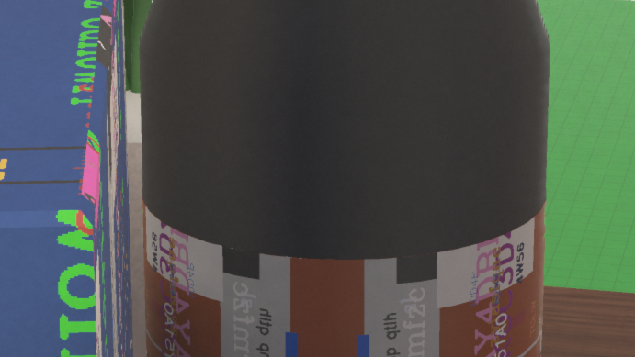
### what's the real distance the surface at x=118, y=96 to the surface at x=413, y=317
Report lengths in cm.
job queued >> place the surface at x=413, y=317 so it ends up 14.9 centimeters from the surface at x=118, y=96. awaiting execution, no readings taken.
roughly 12.3 centimeters

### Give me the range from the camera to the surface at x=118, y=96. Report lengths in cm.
Roughly 21.3 centimeters from the viewpoint.

